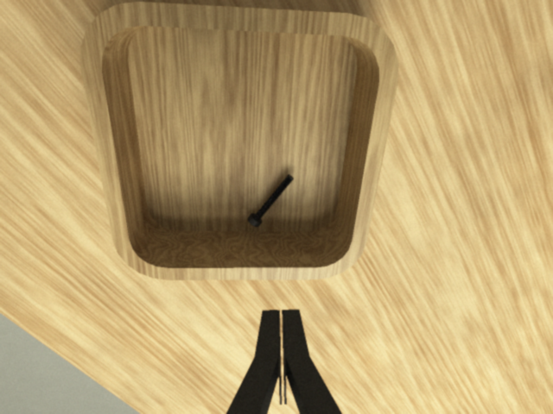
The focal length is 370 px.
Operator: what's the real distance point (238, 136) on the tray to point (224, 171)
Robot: 0.8 inches
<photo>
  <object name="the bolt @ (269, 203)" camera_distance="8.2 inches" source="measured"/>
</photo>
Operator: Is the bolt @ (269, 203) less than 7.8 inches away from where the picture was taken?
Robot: nope
